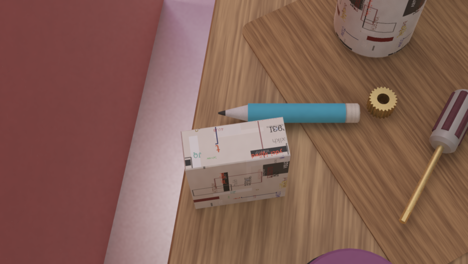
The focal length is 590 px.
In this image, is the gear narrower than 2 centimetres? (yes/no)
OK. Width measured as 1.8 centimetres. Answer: yes
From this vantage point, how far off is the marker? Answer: 38.8 centimetres
